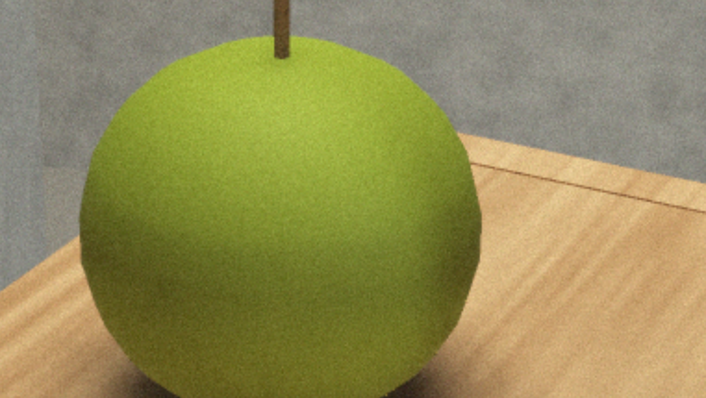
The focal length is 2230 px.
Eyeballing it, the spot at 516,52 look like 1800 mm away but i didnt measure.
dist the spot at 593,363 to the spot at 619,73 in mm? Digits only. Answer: 2895
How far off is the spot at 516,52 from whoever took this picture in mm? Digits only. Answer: 3256
